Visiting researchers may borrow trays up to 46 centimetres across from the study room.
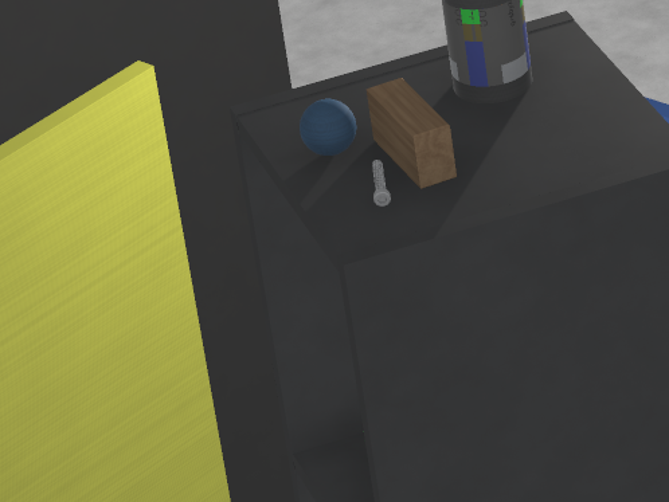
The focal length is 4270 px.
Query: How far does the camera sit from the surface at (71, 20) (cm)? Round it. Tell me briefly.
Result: About 449 centimetres.
